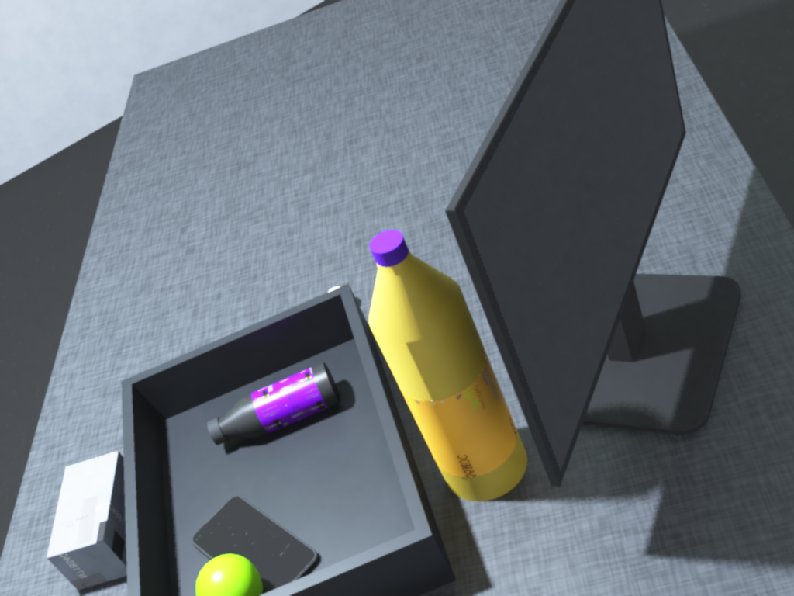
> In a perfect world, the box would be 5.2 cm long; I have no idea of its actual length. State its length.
Probably 14 cm.
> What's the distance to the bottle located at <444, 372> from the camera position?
92.8 cm.
